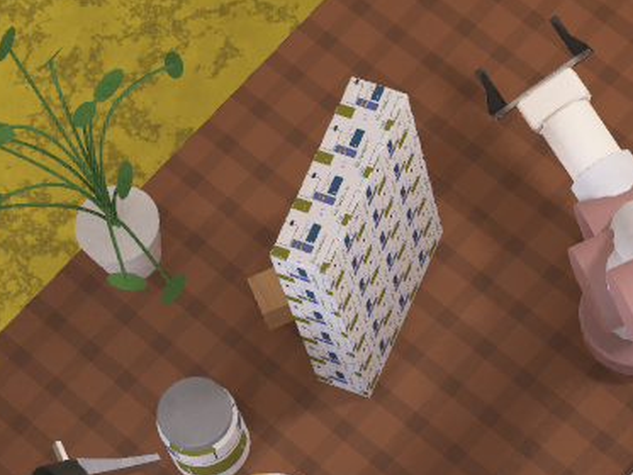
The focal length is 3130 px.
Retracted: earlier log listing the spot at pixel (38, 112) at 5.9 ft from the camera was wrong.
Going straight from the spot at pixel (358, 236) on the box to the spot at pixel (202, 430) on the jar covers 0.9 ft.
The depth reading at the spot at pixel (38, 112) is 14.1 ft.
